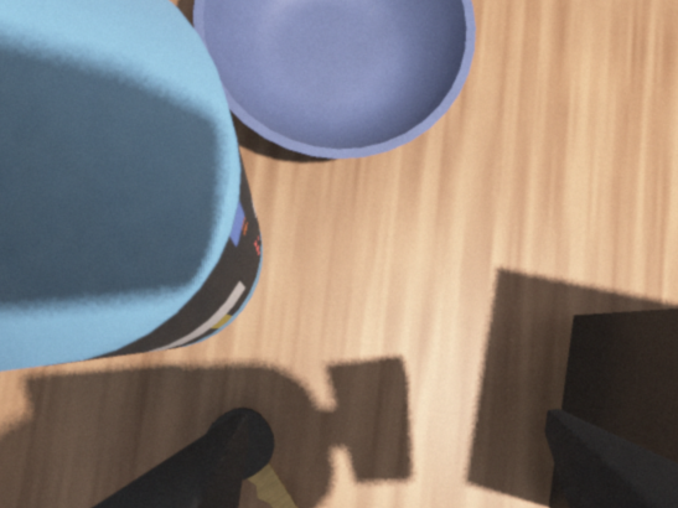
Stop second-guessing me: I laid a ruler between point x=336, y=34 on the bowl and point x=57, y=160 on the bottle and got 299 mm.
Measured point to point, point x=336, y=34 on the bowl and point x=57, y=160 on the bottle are 299 mm apart.
